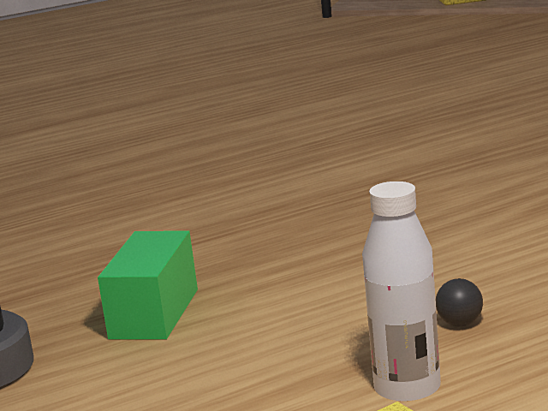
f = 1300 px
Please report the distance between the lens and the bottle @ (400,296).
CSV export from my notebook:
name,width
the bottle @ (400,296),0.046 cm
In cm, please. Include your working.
0.046 cm can't be right, so I'll go by the picture.
Real size ≈ 4.6 cm
Endpoints: (366, 293), (434, 288)
Size in the image = sqrt((434 - 366)^2 + (293 - 288)^2) = 68 px
Depth = focal length * real size / size in the image = 1300 * 4.6 / 68 = 87.9 cm
